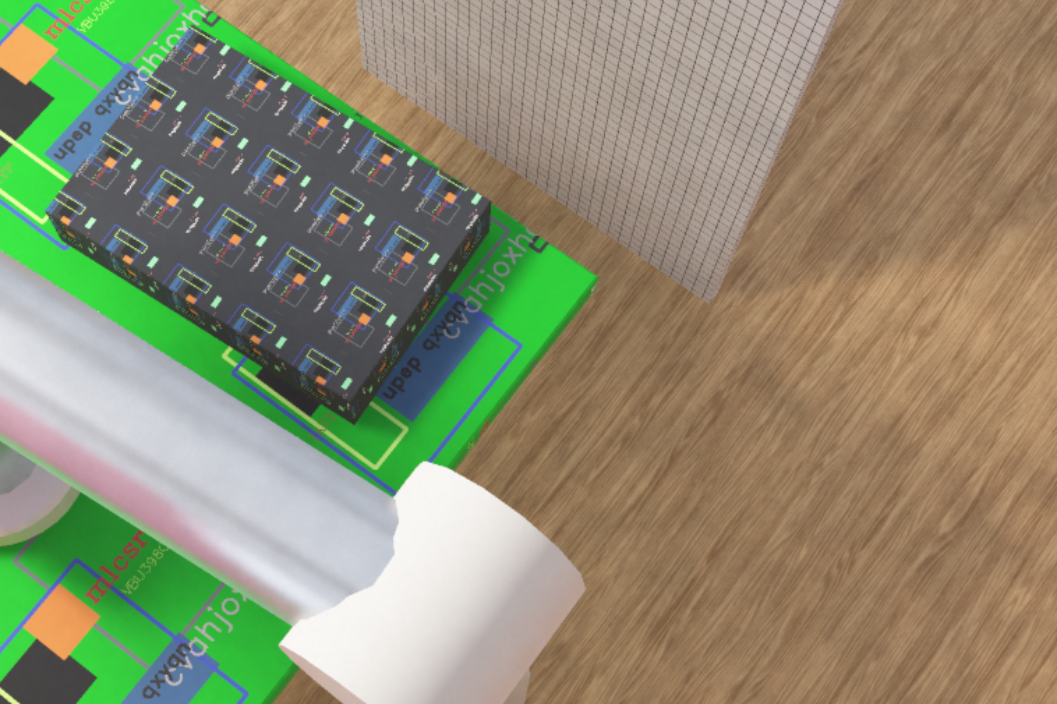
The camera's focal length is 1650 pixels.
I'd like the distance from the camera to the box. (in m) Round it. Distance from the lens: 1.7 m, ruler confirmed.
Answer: 1.7
